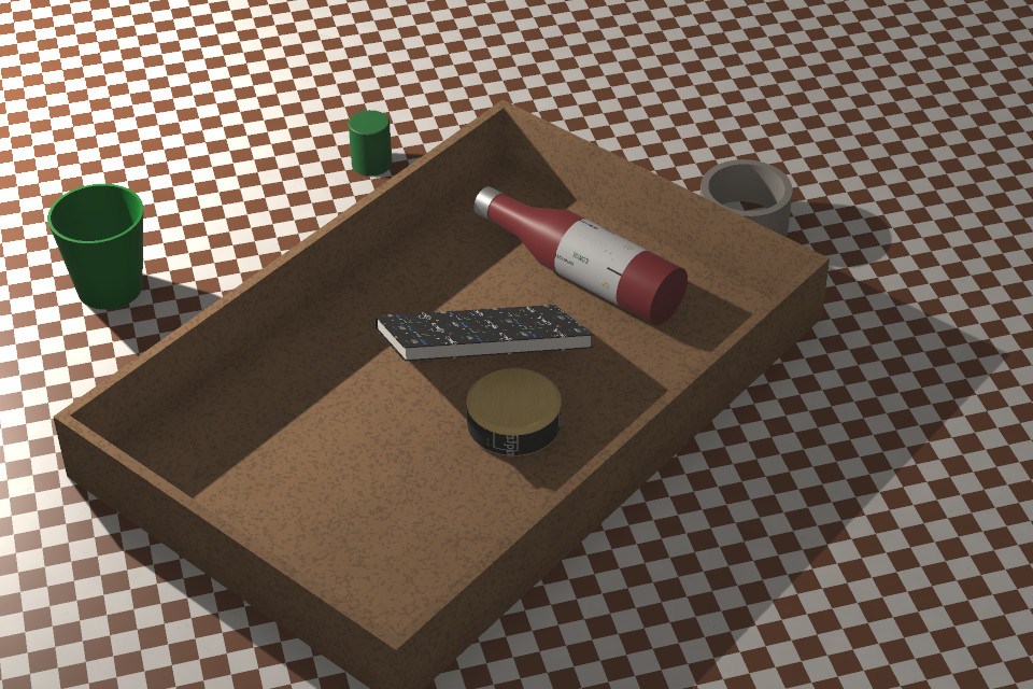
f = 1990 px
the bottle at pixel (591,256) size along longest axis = 0.24 meters
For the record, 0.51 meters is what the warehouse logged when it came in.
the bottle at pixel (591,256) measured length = 0.51 meters
